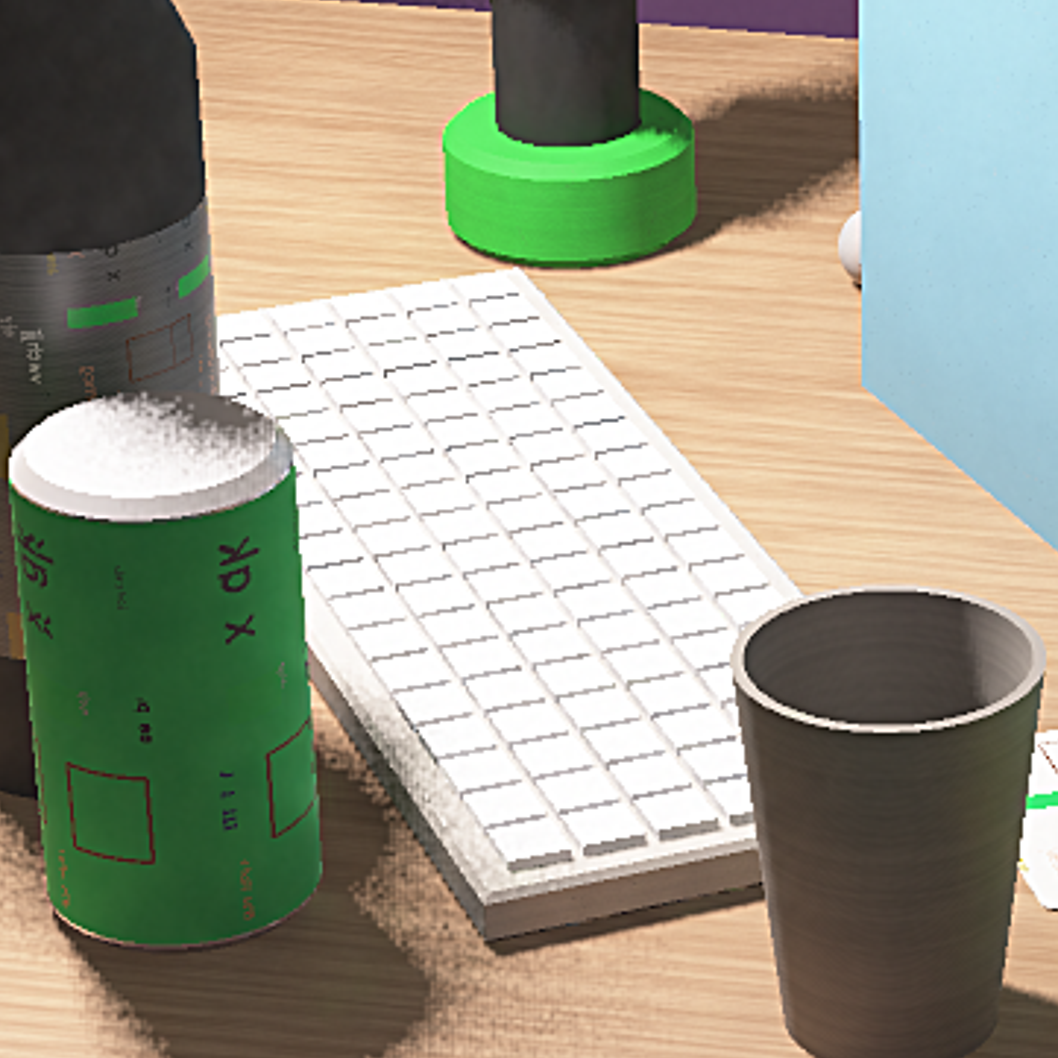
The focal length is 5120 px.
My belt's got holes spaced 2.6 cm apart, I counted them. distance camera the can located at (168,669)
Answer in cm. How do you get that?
Actual size ~ 6.4 cm
Edges: (28, 681), (306, 663)
Apparent size = sqrt((306 - 28)**2 + (681 - 663)**2) = 279 px
Depth = focal length * actual size / apparent size = 5120 * 6.4 / 279 = 117.4 cm
